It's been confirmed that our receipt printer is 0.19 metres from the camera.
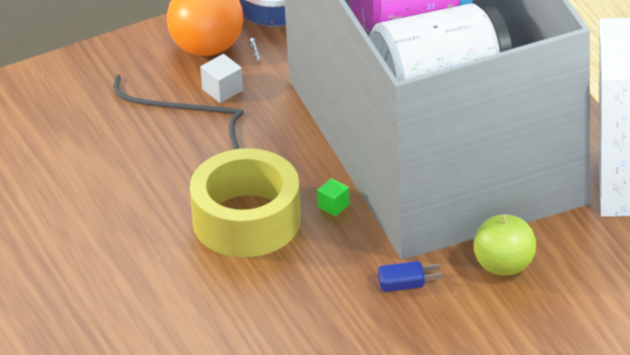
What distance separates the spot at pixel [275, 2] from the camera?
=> ~4.18 metres
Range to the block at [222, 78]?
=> ~4.1 metres
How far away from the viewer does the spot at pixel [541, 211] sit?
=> ~3.96 metres
